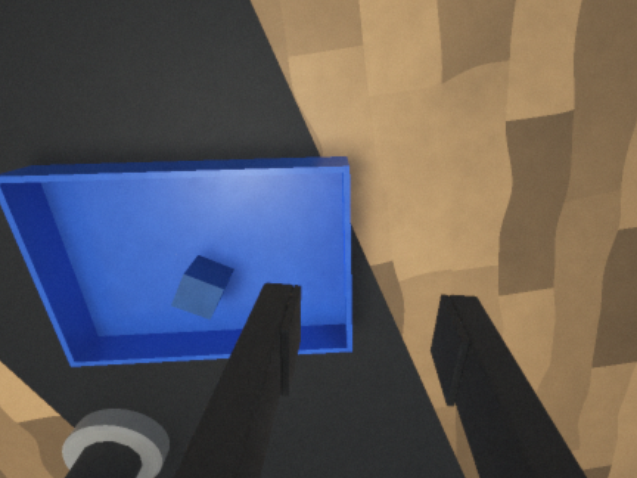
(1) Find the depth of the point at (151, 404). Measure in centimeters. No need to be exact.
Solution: 35 centimeters
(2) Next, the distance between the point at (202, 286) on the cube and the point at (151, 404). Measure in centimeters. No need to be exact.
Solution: 17 centimeters
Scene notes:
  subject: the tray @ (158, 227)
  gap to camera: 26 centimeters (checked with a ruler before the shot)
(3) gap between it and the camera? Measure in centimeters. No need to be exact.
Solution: 26 centimeters
